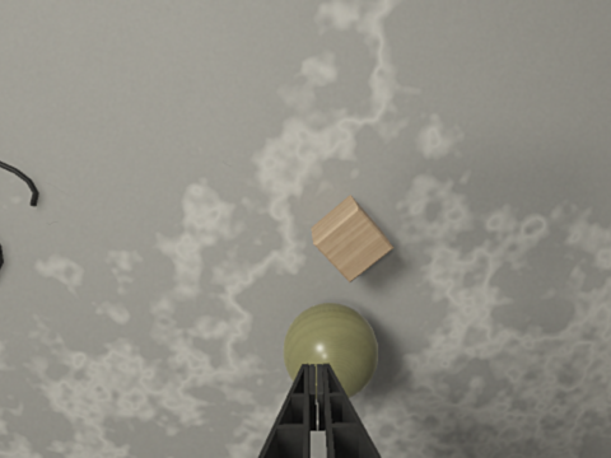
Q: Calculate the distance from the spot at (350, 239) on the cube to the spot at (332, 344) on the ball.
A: Close to 5.3cm.
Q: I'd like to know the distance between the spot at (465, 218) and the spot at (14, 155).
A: Approximately 25cm.
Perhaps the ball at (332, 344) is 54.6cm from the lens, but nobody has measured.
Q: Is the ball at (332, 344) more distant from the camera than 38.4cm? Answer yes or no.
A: No.
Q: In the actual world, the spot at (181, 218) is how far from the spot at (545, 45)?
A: About 21.1cm, straight-line.
